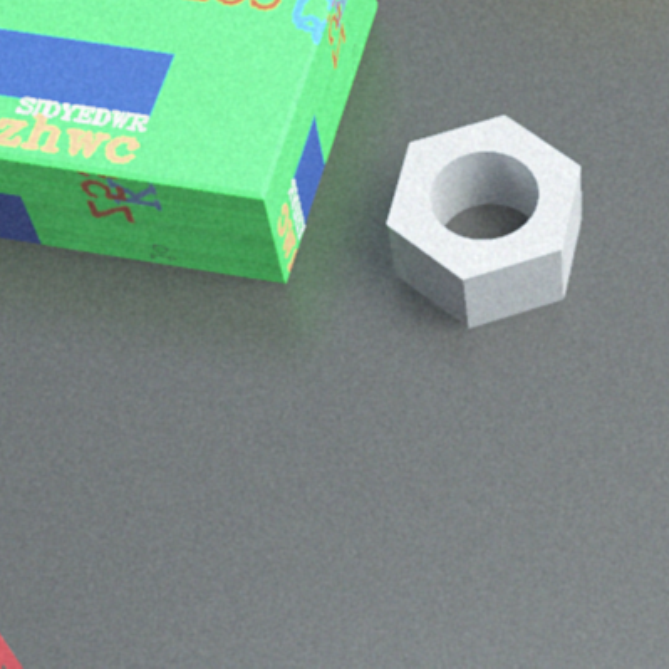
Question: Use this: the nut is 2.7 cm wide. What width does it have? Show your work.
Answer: True size ≈ 2.7 cm (from the question)
There's nothing to calculate: the width is 2.7 cm.
